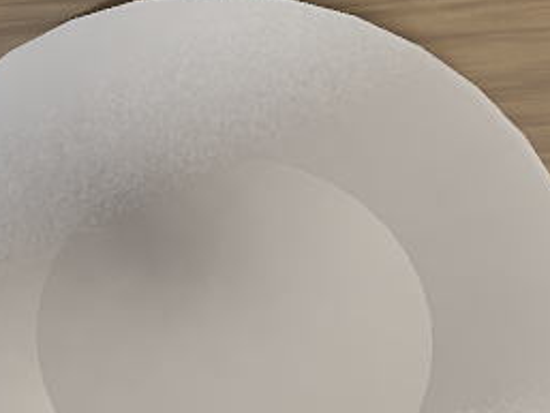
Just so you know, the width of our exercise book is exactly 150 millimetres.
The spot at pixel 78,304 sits 234 millimetres from the camera.
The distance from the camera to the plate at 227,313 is 232 millimetres.
